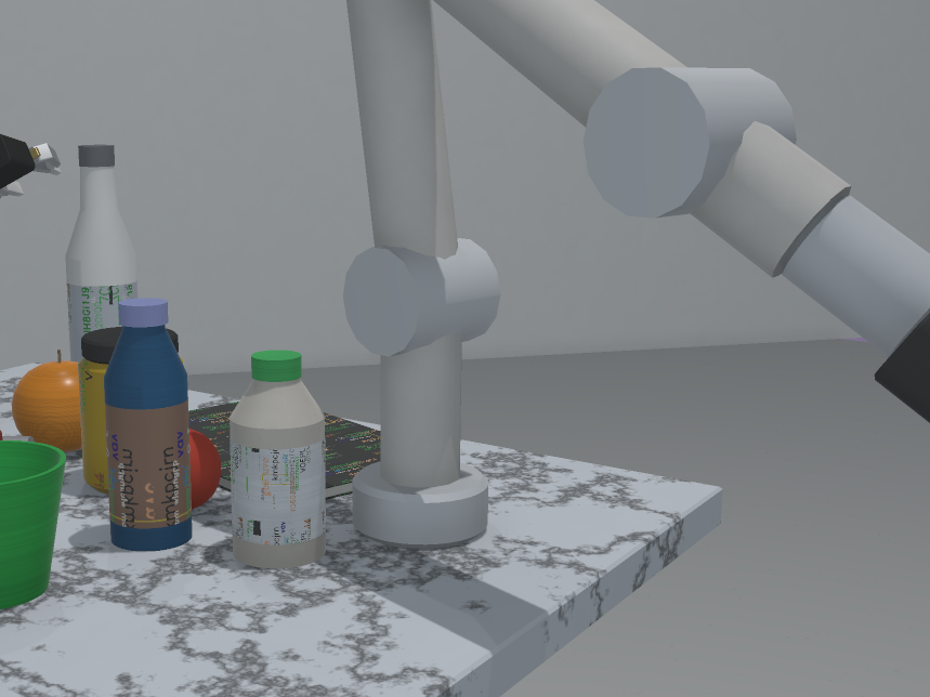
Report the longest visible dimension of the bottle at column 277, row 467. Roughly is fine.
The longest visible dimension of the bottle at column 277, row 467 is 0.13 meters.

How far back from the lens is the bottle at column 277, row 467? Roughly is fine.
The bottle at column 277, row 467 is at a depth of 0.76 meters.

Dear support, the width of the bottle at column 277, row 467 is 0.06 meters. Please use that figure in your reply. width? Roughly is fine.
The physical width of the bottle at column 277, row 467 comes out to 0.06 meters.

